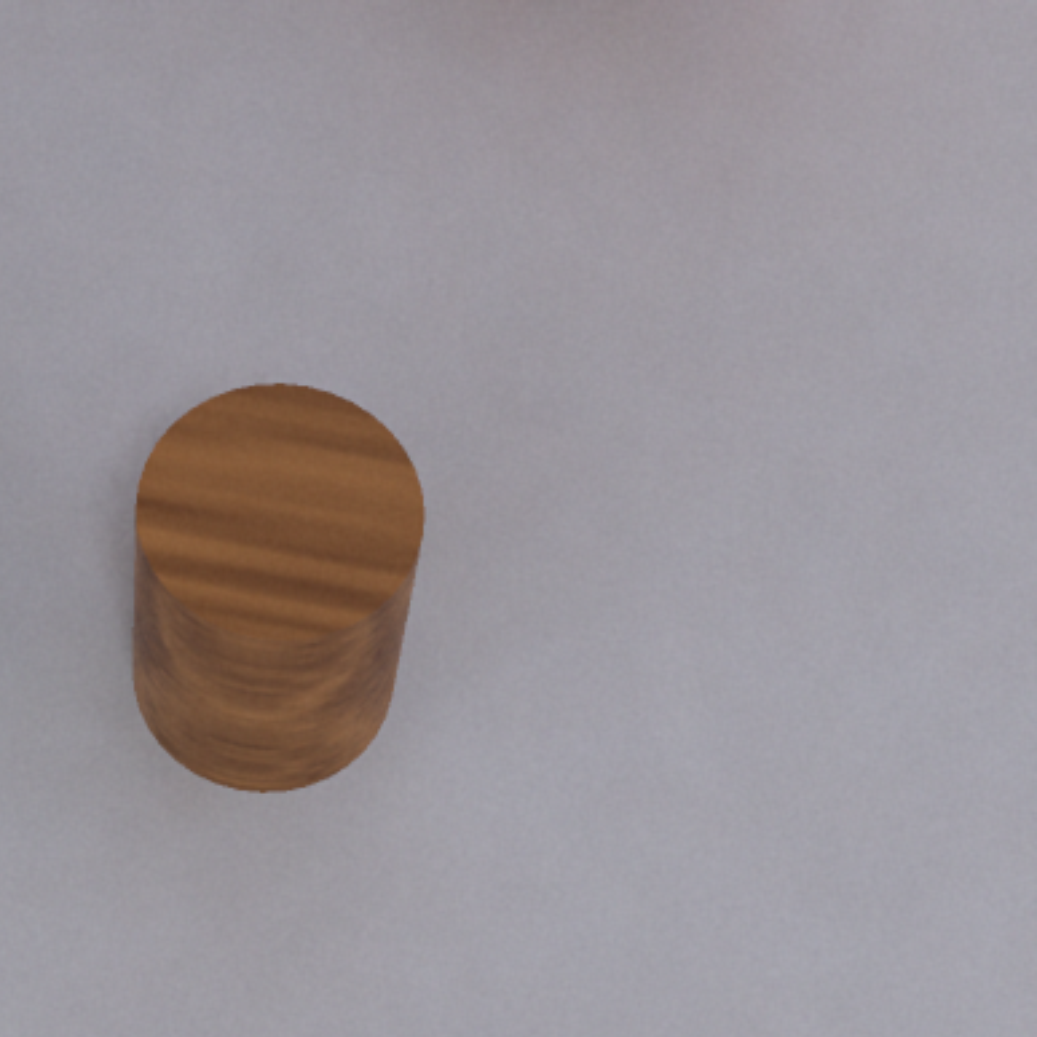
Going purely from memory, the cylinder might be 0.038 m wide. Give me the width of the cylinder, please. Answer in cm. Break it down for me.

Depth ≈ 42.6 cm
Edge pixels: (134, 578), (410, 597)
Size in pixels = √((410 − 134)² + (597 − 578)²) = 277 px
Focal length ≈ 3370 px
True size = depth × size in pixels / focal length = 42.6 × 277 / 3370 = 3.5 cm
